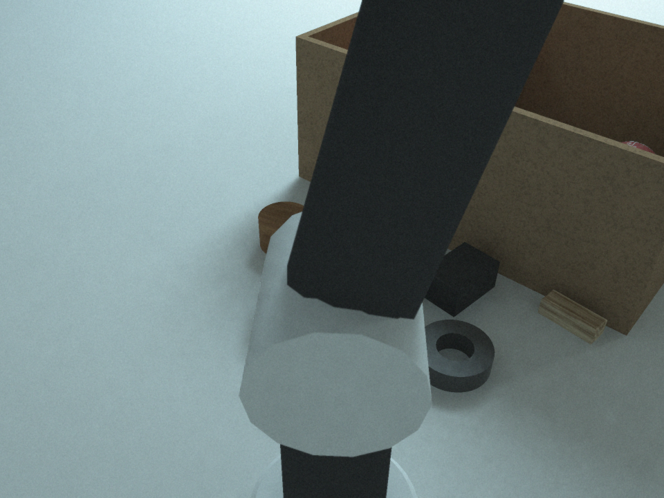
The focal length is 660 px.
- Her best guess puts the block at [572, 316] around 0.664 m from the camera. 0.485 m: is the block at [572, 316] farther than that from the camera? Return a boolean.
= true
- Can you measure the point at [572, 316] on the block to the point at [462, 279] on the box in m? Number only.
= 0.101
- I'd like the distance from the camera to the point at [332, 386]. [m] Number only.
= 0.282
